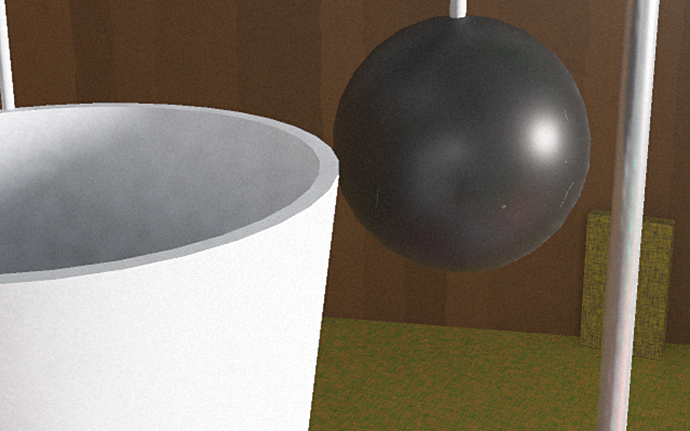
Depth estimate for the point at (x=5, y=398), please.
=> 0.125 m
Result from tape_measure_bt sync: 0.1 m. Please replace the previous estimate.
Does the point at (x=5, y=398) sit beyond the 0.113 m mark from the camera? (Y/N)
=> N
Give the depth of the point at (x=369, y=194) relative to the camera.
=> 0.195 m
